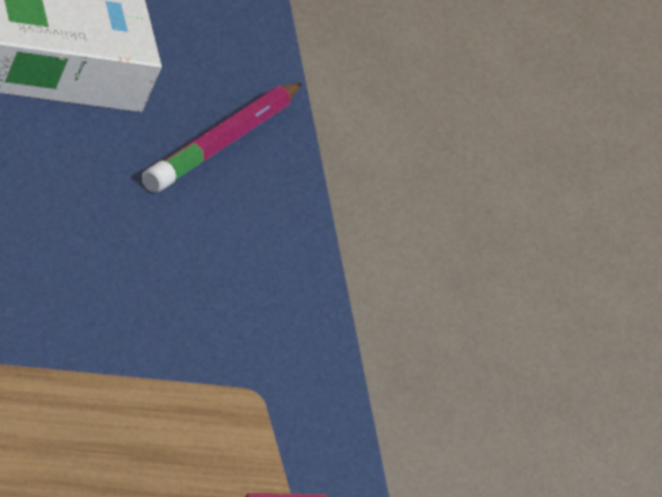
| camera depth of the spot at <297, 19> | 10.8 feet. |
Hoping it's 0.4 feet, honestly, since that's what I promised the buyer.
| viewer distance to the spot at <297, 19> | 10.8 feet. |
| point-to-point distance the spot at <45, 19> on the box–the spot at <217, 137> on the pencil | 0.3 feet. |
